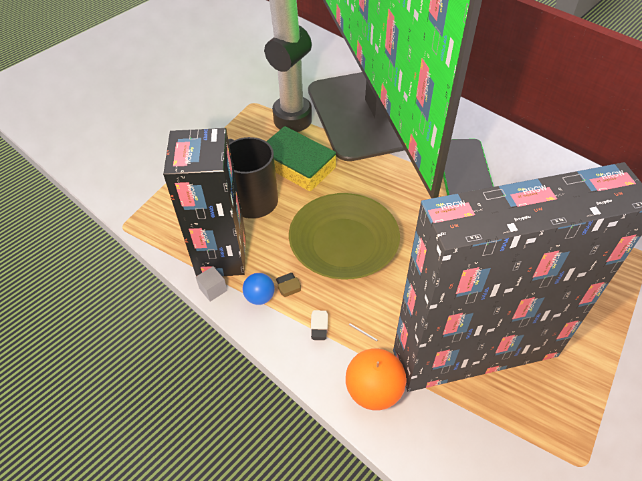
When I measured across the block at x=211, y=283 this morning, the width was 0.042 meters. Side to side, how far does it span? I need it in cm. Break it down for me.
Actual size ≈ 4.2 cm (your figure)
Answer: 4.2 cm
